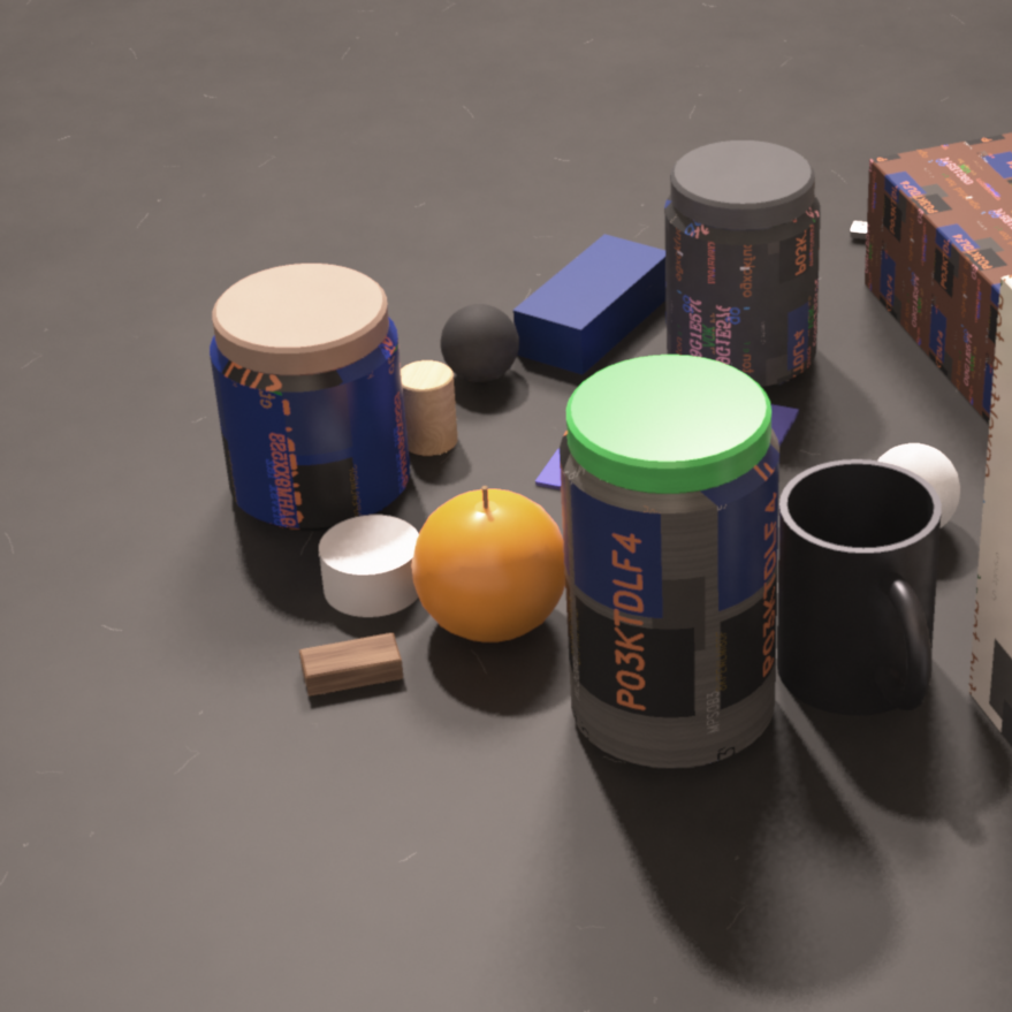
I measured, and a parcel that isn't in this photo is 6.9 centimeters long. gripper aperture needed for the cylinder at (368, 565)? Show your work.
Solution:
Distance ≈ 104.5 cm
Endpoints: (322, 566), (411, 565)
Size in pixels = √((411 − 322)² + (566 − 565)²) = 89 px
Focal length ≈ 2370 px
True size = distance × size in pixels ÷ focal length = 104.5 × 89 ÷ 2370 = 3.9 cm
